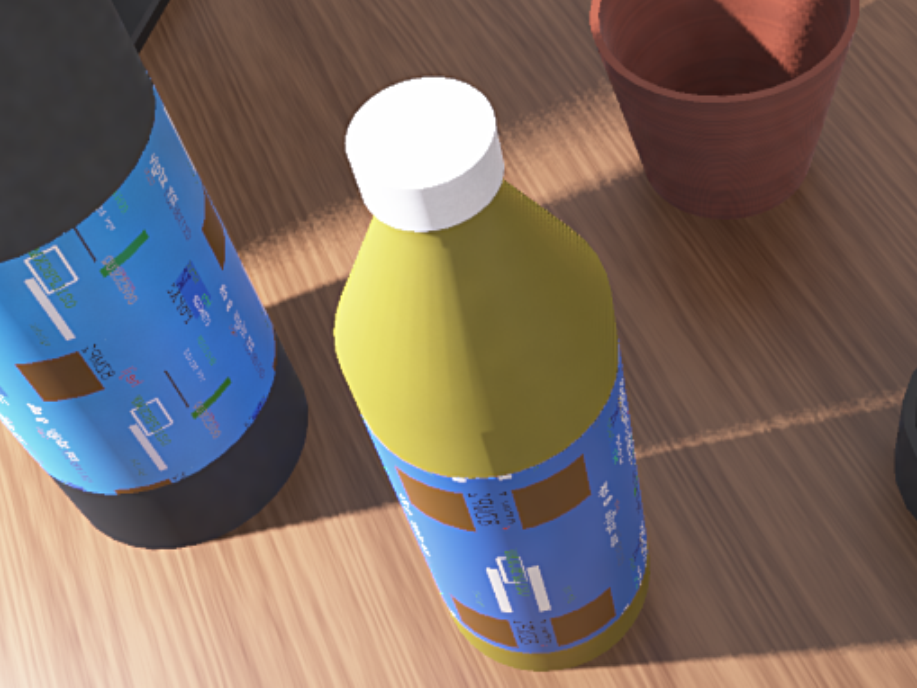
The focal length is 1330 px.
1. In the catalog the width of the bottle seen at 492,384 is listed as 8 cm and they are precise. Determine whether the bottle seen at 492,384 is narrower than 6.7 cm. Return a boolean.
False
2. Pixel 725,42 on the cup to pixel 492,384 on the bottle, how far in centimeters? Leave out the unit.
34.8
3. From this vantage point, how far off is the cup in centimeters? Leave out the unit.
66.4
